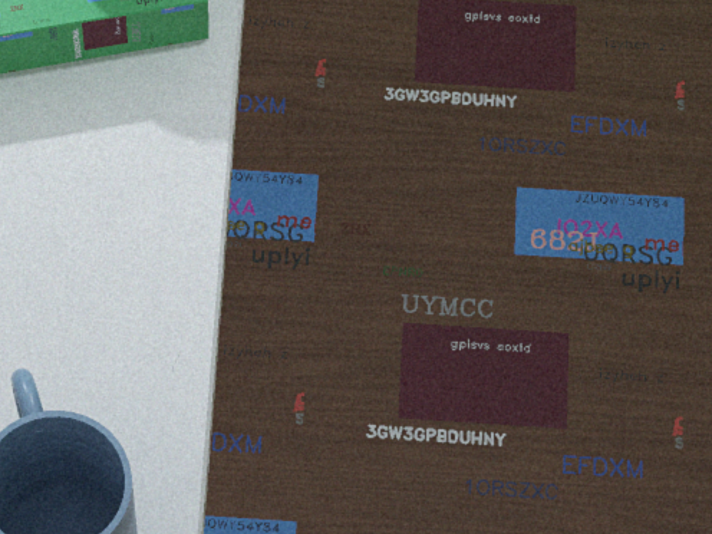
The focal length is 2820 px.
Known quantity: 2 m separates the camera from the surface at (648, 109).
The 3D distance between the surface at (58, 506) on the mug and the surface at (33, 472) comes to 0.03 m.
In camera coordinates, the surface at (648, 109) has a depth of 2 m.
